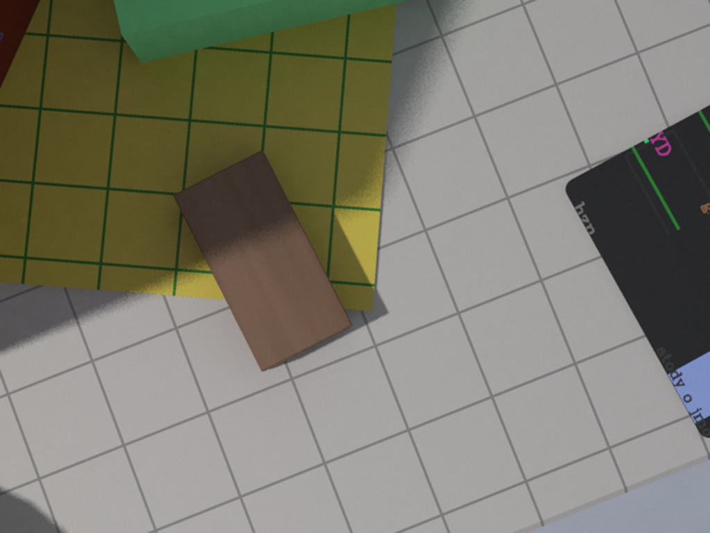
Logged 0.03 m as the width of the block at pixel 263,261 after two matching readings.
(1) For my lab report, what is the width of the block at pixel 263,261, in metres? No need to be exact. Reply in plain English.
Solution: The span of the block at pixel 263,261 from edge to edge is 0.03 m.
